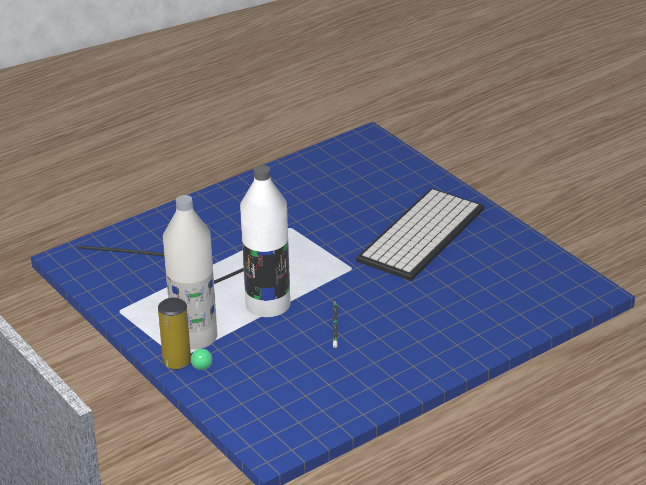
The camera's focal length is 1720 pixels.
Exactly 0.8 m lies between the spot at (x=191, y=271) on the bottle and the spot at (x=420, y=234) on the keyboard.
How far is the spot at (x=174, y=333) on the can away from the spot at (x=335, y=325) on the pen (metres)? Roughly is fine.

I get 0.5 m.

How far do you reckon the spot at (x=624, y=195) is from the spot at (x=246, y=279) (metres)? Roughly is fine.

I get 2.6 m.

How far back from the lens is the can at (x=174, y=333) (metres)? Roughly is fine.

The depth is 4.3 m.

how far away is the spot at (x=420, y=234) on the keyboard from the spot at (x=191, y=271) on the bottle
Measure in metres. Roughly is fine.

From what you told me, 0.8 m.

